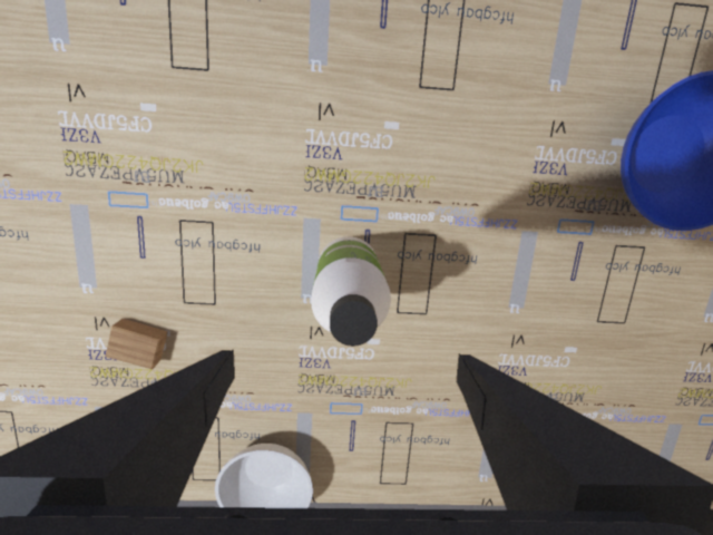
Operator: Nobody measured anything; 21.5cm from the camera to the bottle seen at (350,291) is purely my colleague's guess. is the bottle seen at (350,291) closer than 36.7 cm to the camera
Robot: yes
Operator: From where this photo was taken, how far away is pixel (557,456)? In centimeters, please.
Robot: 8 cm
